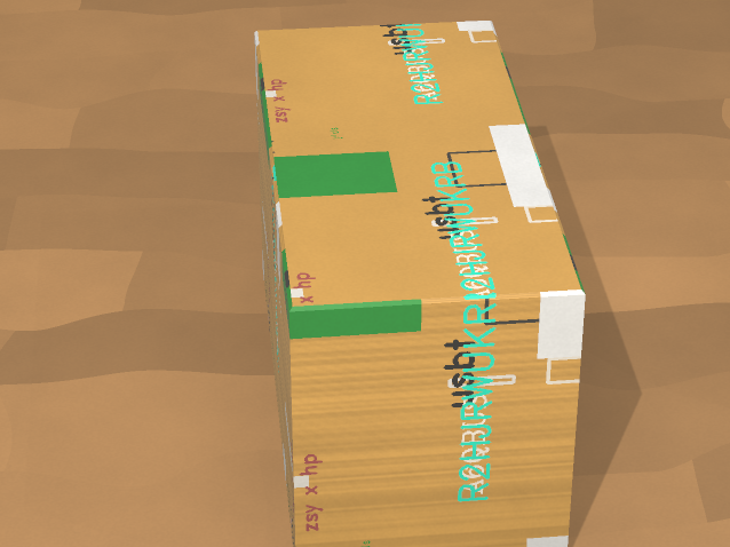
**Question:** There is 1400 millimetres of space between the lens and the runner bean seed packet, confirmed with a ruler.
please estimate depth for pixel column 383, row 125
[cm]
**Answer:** Approx. 49.9 cm

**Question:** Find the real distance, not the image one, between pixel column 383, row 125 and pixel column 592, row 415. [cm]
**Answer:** Approx. 9.6 cm

